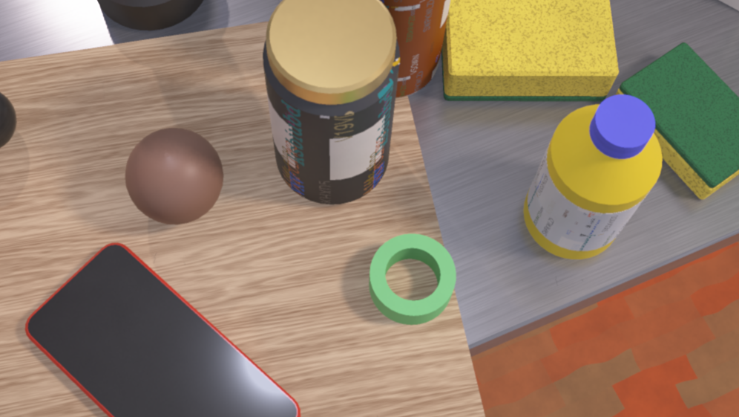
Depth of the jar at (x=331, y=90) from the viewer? I'd say 475 mm.
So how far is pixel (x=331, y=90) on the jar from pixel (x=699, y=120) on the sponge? 257 mm or so.
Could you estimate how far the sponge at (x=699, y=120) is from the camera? 605 mm from the camera.
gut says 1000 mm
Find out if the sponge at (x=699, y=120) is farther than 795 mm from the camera no
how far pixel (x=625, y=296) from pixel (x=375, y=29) About 1142 mm apart.
